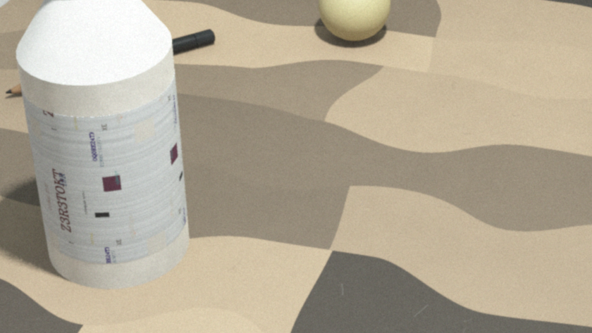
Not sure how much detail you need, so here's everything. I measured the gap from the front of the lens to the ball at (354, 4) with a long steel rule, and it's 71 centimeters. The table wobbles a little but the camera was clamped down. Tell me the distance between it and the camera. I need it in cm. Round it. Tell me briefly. Seen from the camera, the ball at (354, 4) lies at a depth of 71 centimeters.
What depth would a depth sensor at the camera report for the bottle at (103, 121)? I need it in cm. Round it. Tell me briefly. The camera is separated from the bottle at (103, 121) by 51 centimeters.
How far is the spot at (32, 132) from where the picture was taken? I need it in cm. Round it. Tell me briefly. The spot at (32, 132) sits 53 centimeters from the camera.
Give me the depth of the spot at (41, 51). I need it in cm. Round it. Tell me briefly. The camera sees the spot at (41, 51) at a depth of 51 centimeters.
